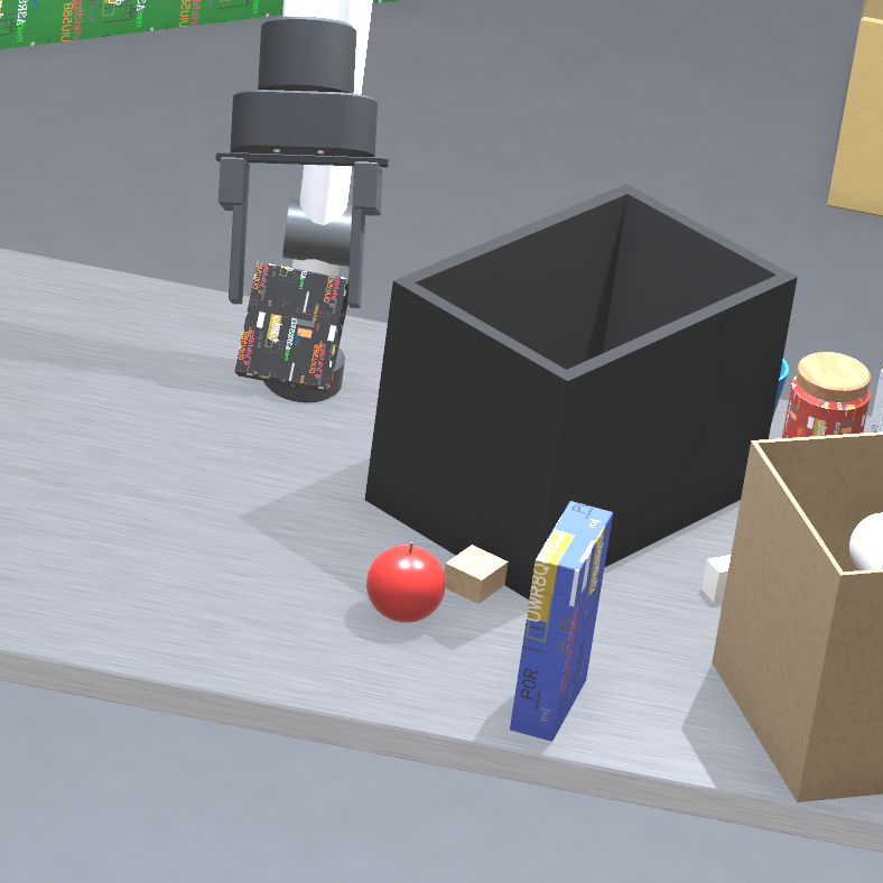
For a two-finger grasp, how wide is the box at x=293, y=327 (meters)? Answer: Roughly 0.07 metres.
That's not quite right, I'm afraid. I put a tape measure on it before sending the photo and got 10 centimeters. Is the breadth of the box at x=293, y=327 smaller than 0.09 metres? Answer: No.
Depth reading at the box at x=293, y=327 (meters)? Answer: Roughly 4.91 metres.
